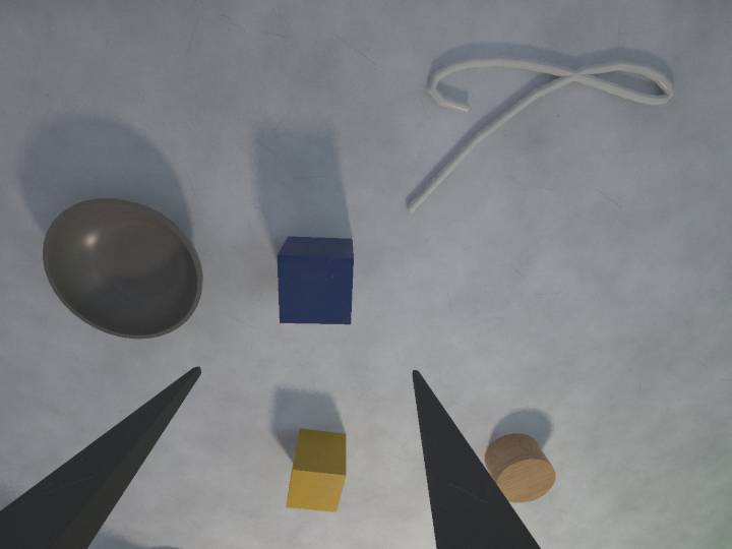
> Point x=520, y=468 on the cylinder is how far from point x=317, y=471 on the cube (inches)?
around 7.3 inches
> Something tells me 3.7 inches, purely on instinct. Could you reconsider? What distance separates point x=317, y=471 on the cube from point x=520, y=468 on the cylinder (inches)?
around 7.3 inches
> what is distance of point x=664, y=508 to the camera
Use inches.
around 15.7 inches
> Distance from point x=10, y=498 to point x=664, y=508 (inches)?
around 27.1 inches
